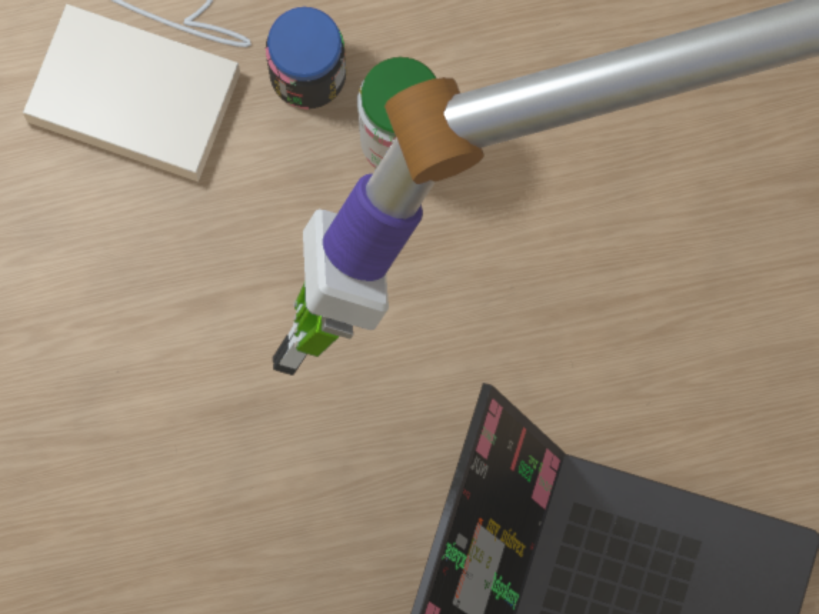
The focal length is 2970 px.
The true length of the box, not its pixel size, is 0.16 m.
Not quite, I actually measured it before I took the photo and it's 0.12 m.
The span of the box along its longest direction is 0.12 m.
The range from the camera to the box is 1.88 m.
